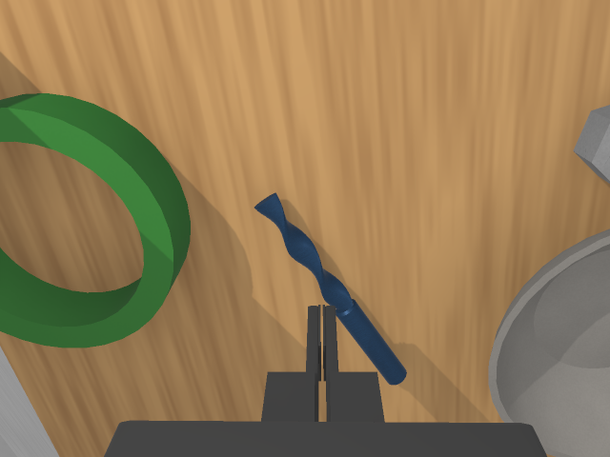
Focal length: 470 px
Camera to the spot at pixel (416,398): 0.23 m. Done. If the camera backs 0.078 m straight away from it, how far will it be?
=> 0.308 m
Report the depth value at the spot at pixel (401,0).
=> 0.152 m
